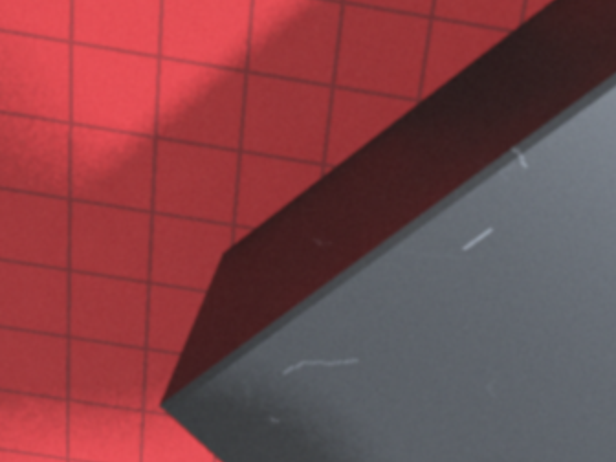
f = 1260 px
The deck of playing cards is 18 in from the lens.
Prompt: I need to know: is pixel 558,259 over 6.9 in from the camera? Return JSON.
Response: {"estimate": false}

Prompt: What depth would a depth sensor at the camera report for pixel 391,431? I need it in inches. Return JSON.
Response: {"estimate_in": 5.5}

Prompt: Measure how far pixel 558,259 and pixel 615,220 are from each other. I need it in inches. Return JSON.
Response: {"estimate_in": 0.3}

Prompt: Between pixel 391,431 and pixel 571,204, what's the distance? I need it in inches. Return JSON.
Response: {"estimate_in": 1.3}

